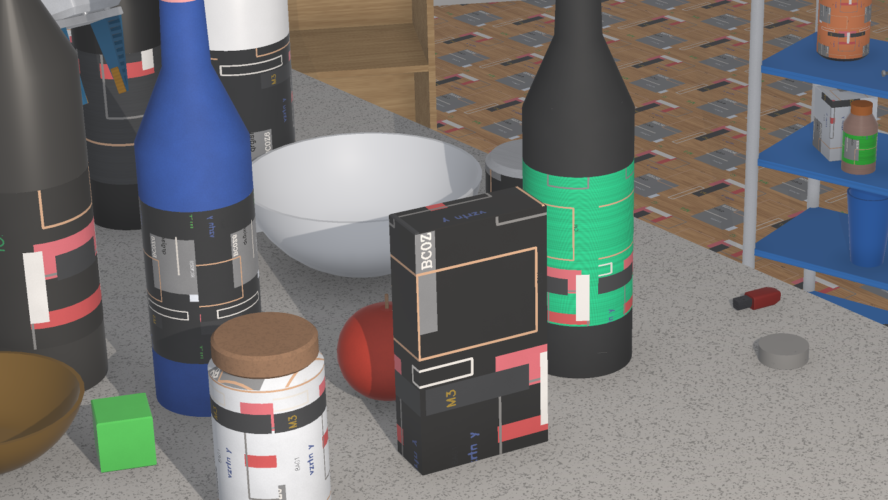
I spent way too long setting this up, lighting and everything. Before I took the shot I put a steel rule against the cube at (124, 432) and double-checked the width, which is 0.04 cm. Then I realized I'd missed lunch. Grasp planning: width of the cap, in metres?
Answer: Approximately 0.03 meters
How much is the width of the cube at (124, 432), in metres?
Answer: That 0.04 cm doesn't fit this picture. I'd estimate 0.04 meters.
